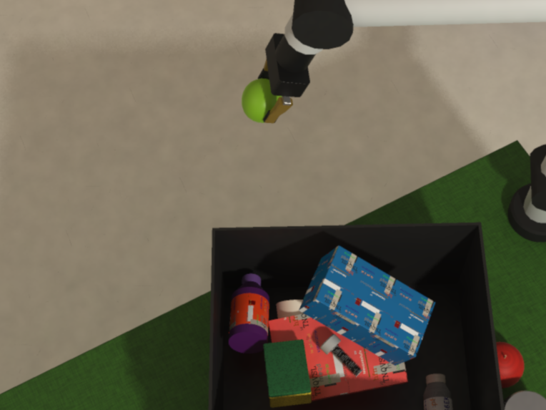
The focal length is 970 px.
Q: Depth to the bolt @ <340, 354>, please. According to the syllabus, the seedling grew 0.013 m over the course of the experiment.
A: 1.44 m.
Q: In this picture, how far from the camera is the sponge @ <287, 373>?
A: 1.41 m.
